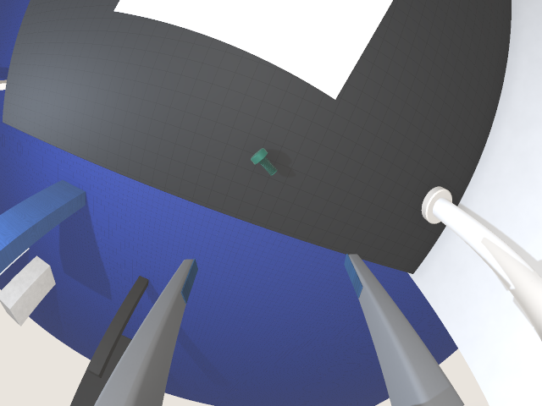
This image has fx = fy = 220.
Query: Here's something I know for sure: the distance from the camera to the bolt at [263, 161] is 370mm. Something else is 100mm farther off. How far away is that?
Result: 470mm
